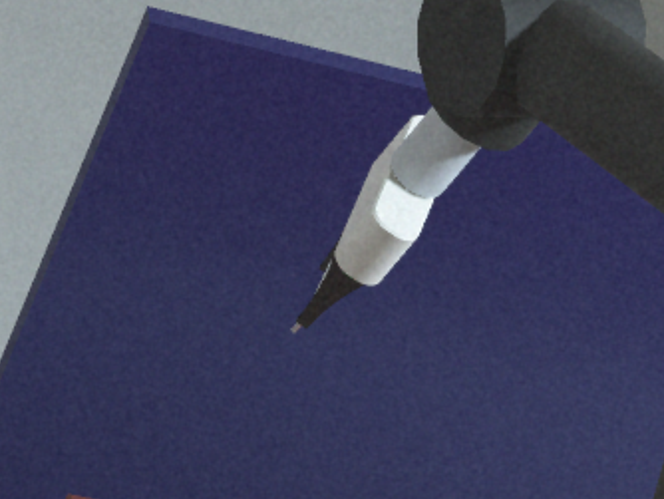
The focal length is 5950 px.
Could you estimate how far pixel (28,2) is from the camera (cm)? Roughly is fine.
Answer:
about 597 centimetres
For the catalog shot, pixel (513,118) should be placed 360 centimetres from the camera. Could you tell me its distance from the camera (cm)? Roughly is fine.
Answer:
about 393 centimetres
